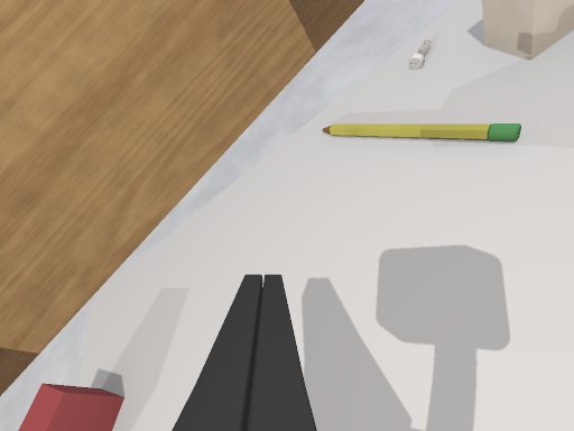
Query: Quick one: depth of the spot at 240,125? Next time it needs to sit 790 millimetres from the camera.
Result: approximately 685 millimetres
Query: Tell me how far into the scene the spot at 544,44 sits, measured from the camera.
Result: approximately 179 millimetres
